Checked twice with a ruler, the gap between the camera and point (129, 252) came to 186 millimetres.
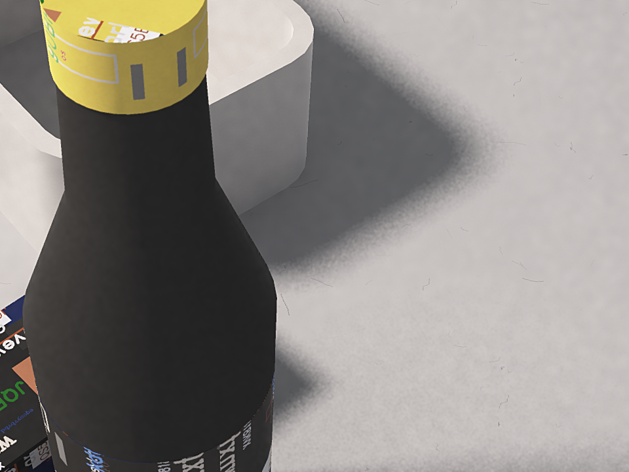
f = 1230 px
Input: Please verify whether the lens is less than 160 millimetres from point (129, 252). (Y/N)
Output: N
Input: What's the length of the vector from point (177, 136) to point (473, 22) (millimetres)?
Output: 273
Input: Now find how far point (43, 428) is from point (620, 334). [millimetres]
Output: 160
